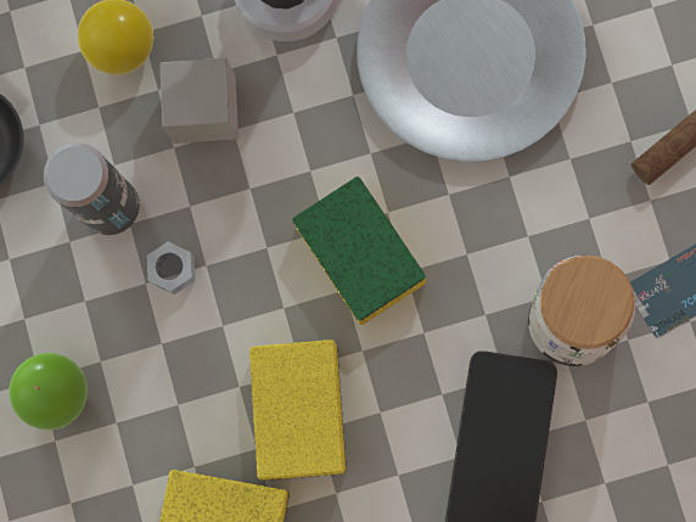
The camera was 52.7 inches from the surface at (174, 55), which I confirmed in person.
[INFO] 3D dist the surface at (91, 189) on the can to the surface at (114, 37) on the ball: 6.4 inches
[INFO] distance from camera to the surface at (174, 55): 52.7 inches
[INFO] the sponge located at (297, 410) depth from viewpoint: 49.1 inches
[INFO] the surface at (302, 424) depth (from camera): 49.1 inches
